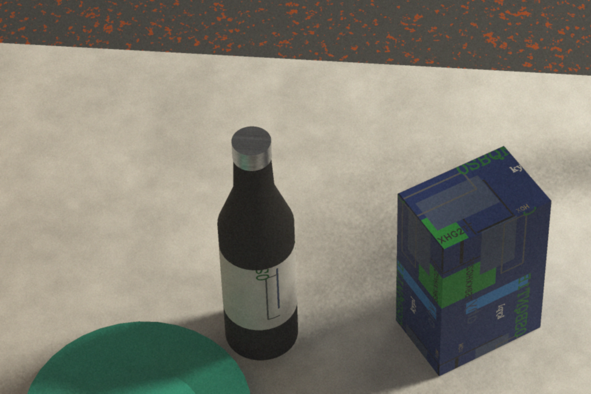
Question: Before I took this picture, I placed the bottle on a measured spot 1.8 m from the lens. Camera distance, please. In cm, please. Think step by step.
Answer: Depth = 180.0 cm (from the question)
There's nothing to calculate: the depth is 180.0 cm.
